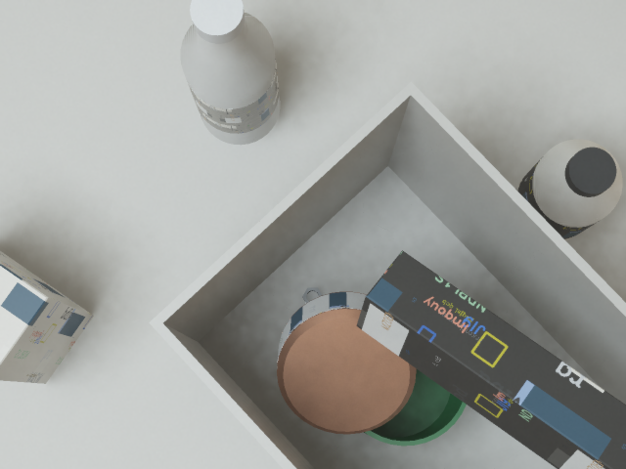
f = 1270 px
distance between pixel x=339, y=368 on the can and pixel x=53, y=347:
213 mm
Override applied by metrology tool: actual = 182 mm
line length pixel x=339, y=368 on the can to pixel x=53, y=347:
182 mm
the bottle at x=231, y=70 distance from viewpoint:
661 mm
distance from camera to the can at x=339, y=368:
658 mm
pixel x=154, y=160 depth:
801 mm
